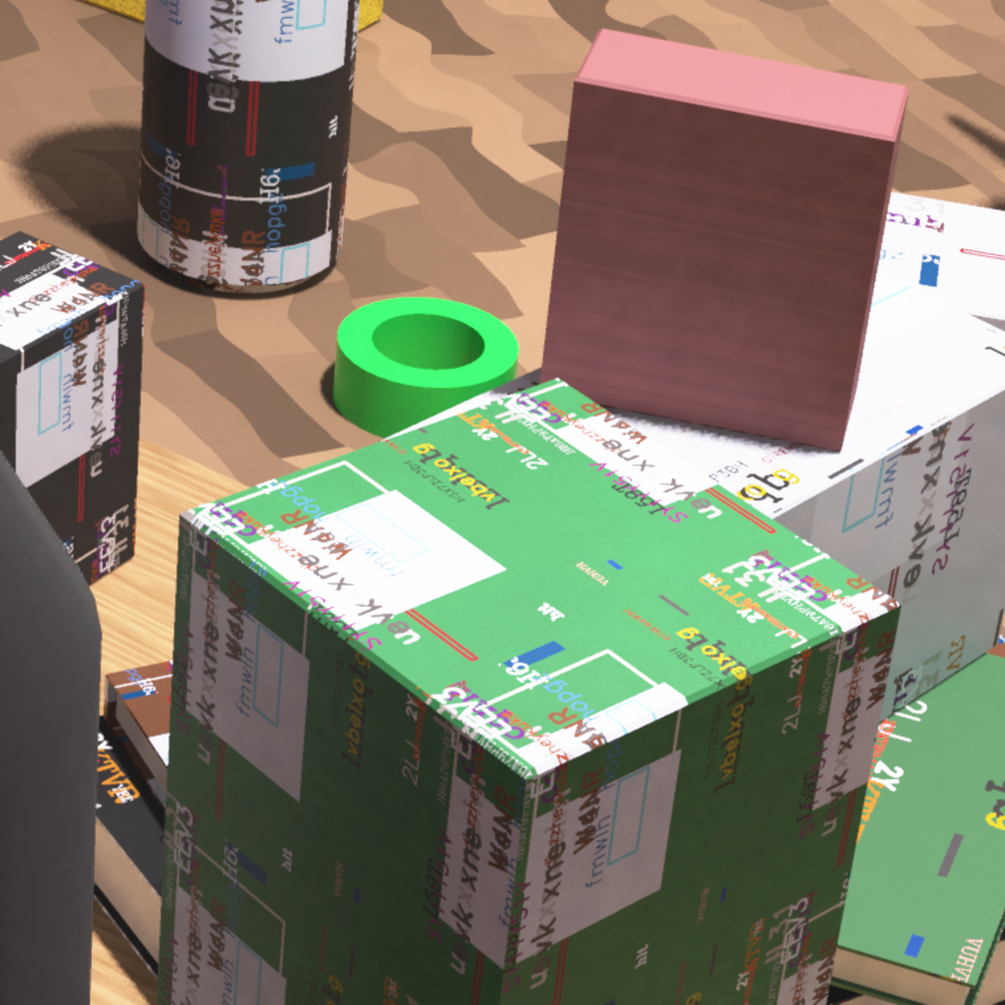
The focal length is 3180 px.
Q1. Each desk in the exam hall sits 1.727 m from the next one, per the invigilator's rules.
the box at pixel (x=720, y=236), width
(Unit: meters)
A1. Width-wise, the box at pixel (x=720, y=236) comes in at 0.065 m.

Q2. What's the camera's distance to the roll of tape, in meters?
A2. The depth of the roll of tape is 0.92 m.

